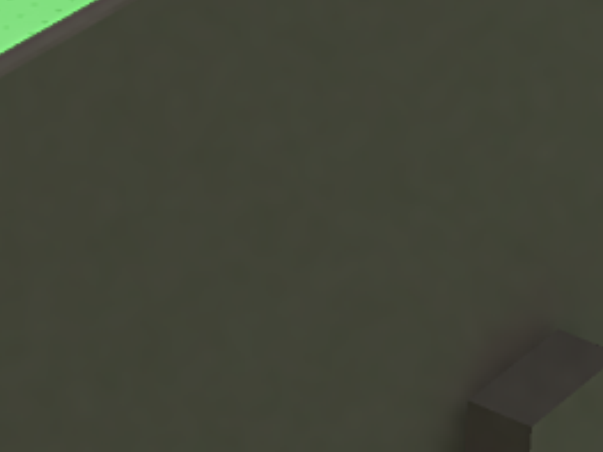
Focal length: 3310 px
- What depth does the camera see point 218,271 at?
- ~934mm
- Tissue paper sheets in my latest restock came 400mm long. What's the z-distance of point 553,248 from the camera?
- ~1103mm
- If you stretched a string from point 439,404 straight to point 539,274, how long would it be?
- ~62mm
